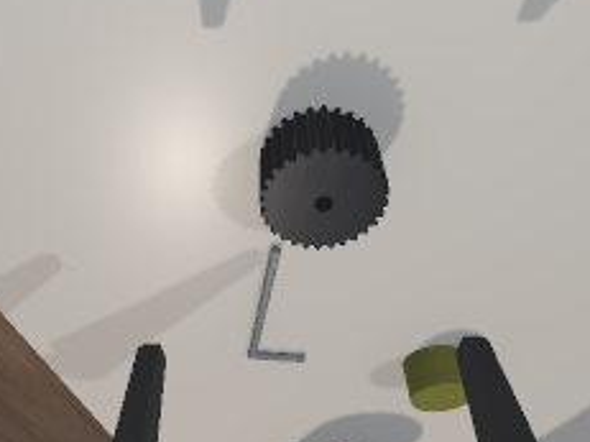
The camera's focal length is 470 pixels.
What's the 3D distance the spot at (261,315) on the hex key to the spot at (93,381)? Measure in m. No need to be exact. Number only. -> 0.12
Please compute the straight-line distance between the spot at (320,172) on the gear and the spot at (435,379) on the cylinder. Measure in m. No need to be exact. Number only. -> 0.15
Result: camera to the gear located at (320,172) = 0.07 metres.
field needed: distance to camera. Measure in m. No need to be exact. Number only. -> 0.07
